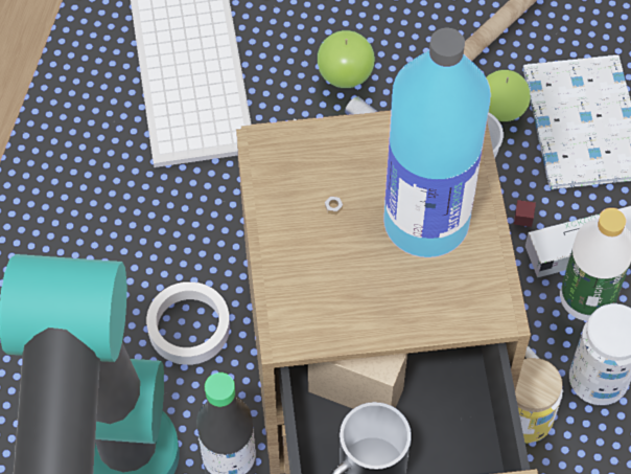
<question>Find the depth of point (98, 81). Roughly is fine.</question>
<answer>approximately 211 centimeters</answer>
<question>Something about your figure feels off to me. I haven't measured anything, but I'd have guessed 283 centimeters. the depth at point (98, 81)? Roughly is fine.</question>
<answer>approximately 211 centimeters</answer>
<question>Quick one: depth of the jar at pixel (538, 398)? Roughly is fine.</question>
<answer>approximately 178 centimeters</answer>
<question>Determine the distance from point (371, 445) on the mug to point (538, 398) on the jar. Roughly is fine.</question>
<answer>approximately 21 centimeters</answer>
